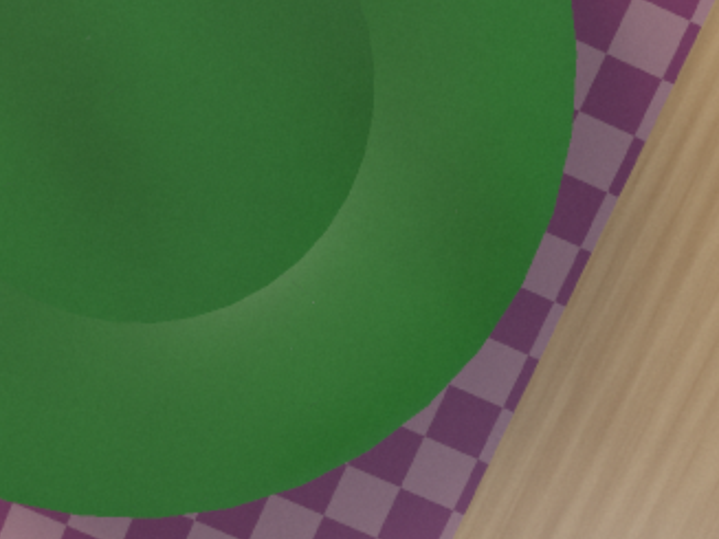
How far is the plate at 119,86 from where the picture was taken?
About 0.166 metres.
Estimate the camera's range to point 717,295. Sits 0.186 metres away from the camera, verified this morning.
You said it's 0.186 metres.
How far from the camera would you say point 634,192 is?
0.182 metres from the camera.
